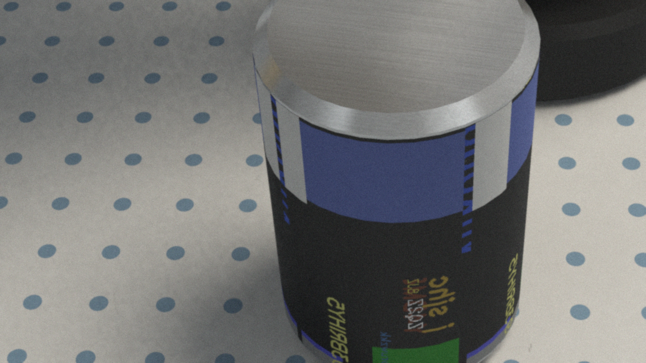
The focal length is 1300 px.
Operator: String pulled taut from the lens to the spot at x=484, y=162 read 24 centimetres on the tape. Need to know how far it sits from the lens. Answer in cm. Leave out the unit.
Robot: 24
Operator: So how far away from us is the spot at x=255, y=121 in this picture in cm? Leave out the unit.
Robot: 34.9
